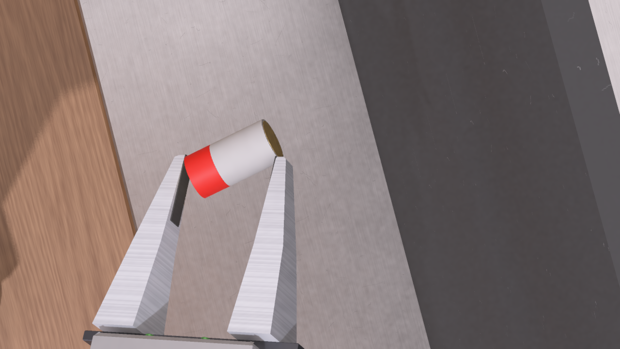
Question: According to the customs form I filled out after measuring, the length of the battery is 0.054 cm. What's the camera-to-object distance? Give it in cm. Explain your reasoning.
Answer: 0.054 cm can't be right, so I'll go by the picture.
Real size: about 5.4 cm
Edges: (190, 179), (276, 137)
Size in the image = sqrt((276 - 190)^2 + (179 - 137)^2) = 96 px
Focal length: about 2140 px
Distance = focal length * real size / size in the image = 2140 * 5.4 / 96 = 120.4 cm
